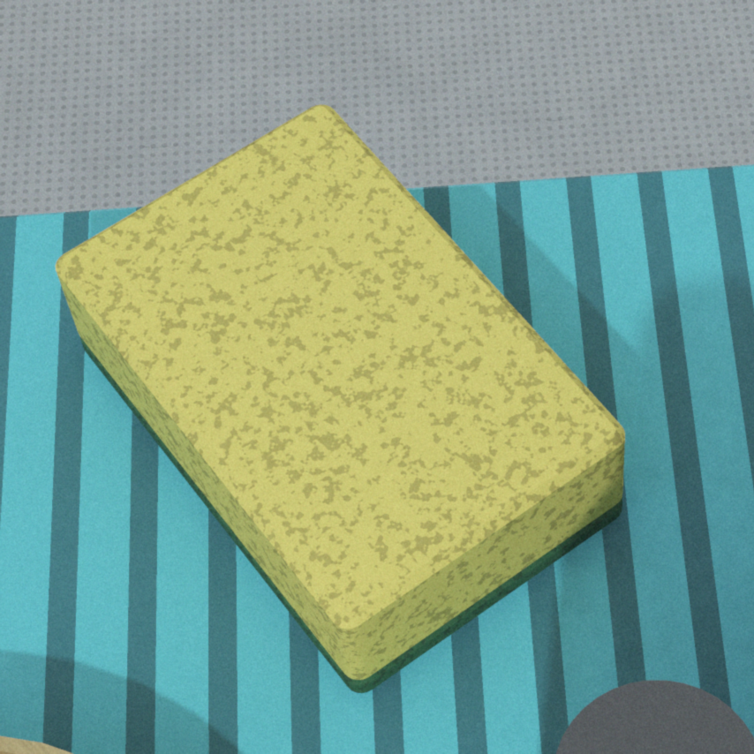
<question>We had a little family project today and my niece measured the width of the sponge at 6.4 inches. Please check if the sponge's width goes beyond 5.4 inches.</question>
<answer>yes</answer>
